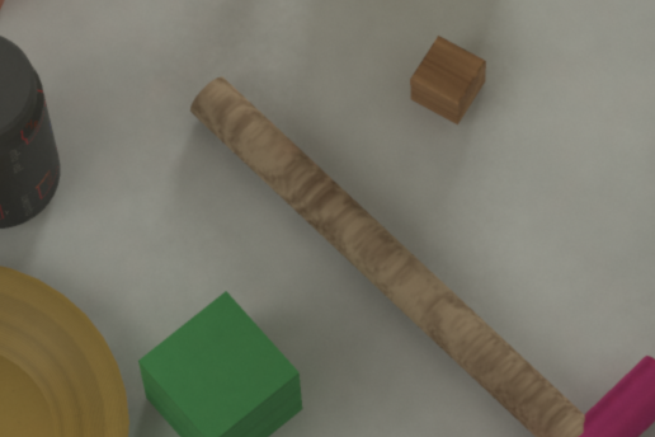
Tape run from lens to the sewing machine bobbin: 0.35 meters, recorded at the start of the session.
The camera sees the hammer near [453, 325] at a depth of 1.87 meters.
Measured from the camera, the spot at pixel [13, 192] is 1.87 meters away.
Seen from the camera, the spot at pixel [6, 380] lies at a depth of 1.88 meters.
